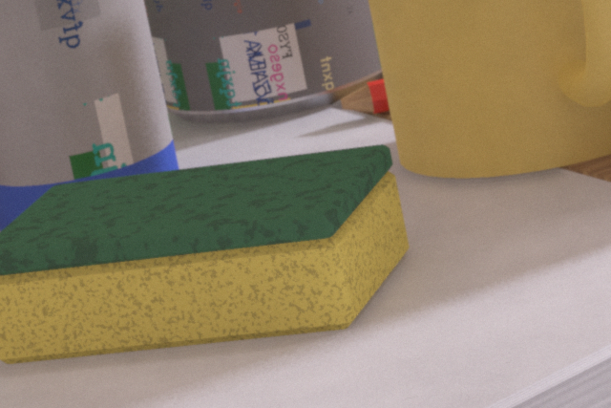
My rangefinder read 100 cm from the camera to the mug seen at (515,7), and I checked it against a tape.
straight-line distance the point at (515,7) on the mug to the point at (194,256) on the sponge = 15 cm
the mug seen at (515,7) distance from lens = 100 cm
